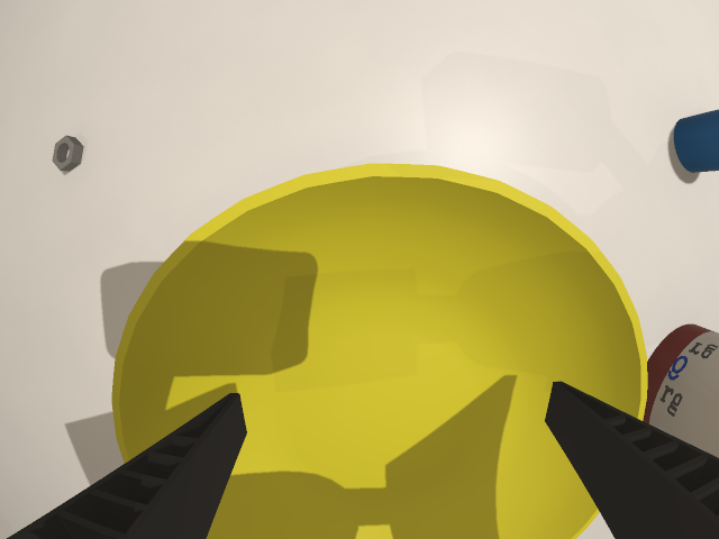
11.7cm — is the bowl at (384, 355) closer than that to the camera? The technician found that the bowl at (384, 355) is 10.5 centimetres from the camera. Yep.
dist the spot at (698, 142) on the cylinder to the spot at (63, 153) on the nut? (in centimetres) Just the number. 23.1
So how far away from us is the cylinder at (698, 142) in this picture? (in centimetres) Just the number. 8.5
